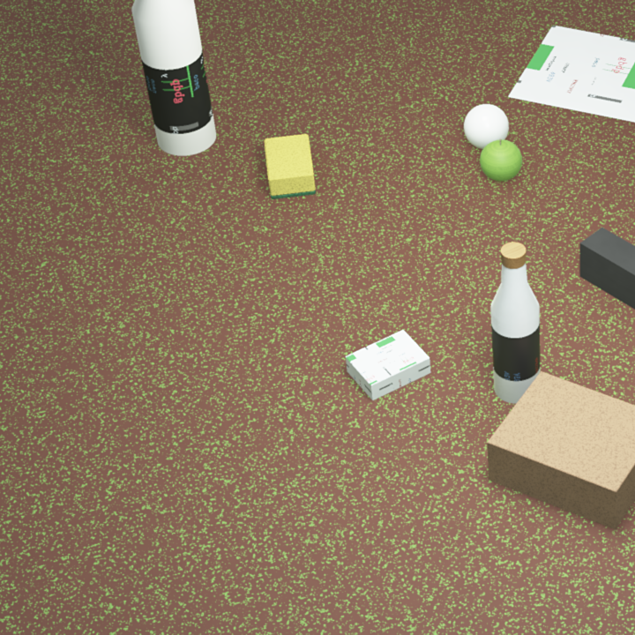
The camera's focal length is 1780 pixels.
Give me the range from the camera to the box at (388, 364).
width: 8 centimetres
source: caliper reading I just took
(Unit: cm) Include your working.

Real size = 8.0 cm (as stated)
Edge pixels: (355, 380), (420, 349)
Size in the image = √((420 - 355)² + (380 - 349)²) = 72 px
Distance from the camera = focal length · real size / size in the image = 1780 · 8.0 / 72 = 197.8 cm
